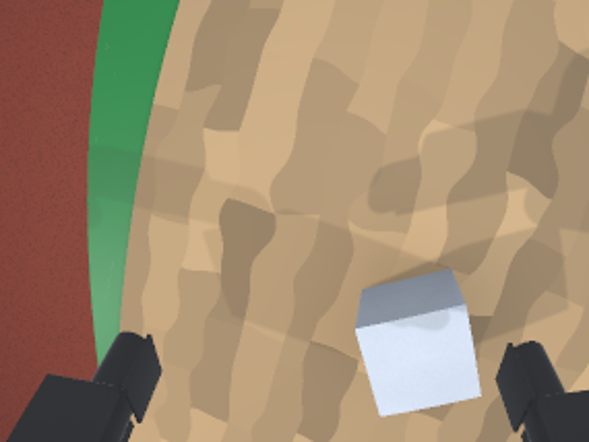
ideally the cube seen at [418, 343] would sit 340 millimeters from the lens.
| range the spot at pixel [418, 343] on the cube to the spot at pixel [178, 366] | 126 millimeters. |
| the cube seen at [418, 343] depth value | 138 millimeters. |
